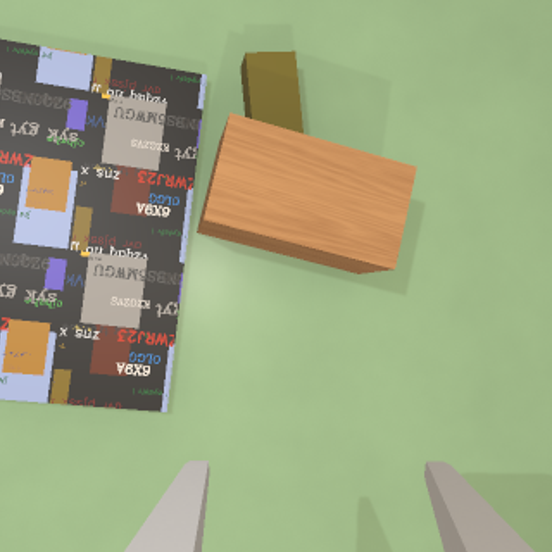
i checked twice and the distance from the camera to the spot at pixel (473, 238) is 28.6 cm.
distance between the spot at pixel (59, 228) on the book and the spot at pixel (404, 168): 13.9 cm
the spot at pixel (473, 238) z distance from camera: 28.6 cm
